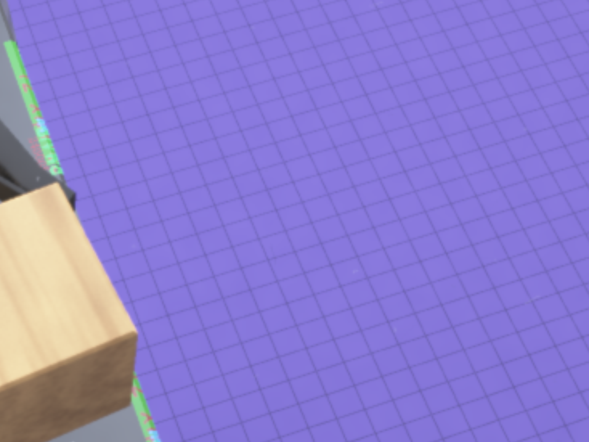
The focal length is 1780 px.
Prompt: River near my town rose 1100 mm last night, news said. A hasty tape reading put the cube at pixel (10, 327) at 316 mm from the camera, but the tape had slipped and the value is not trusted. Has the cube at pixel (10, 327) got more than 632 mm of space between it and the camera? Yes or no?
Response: No

